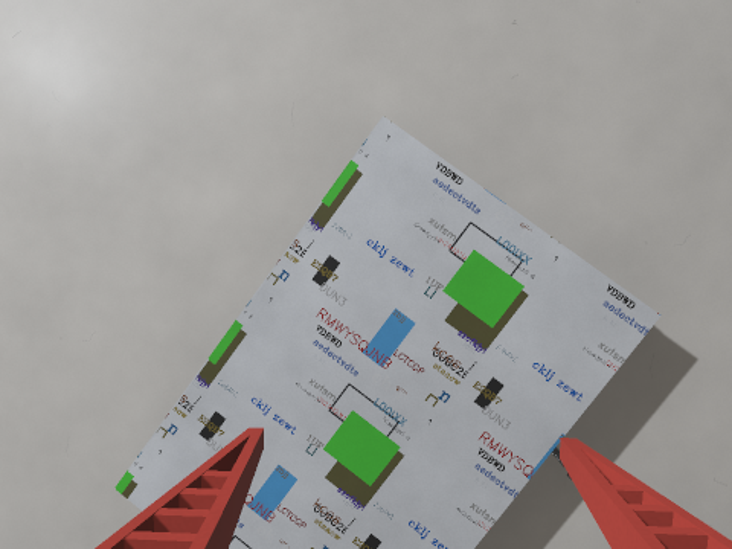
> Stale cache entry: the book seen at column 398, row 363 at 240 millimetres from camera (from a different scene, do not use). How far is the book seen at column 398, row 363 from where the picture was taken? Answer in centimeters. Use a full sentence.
Seen from the camera, the book seen at column 398, row 363 lies at a depth of 32.4 centimetres.
